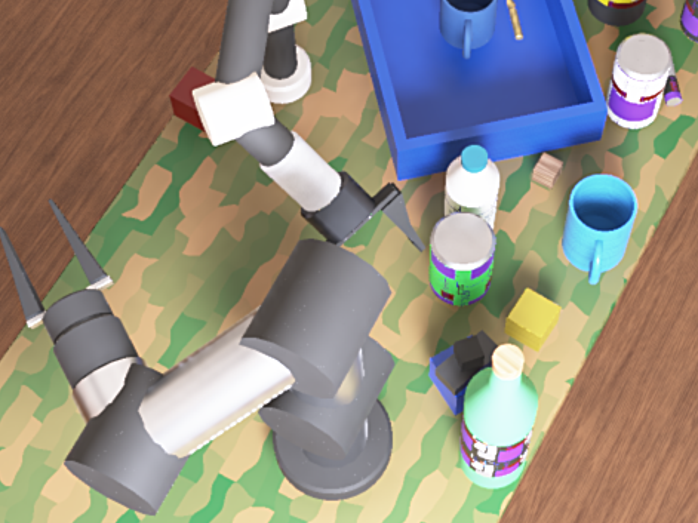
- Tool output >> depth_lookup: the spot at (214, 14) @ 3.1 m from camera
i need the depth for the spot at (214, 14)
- 3.1 m
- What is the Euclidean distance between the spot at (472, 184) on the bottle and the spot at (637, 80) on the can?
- approx. 0.25 m
